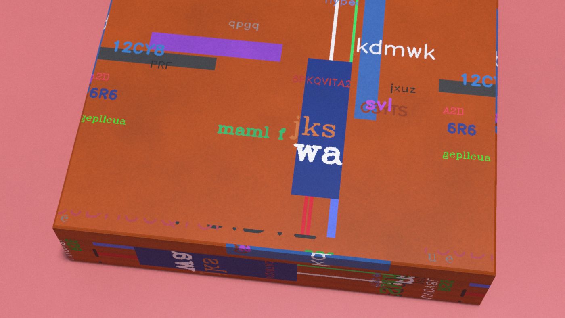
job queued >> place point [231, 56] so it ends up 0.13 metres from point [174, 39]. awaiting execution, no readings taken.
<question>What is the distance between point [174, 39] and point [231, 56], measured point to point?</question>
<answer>About 0.02 metres, straight-line.</answer>
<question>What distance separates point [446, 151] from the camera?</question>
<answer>Approximately 0.29 metres.</answer>
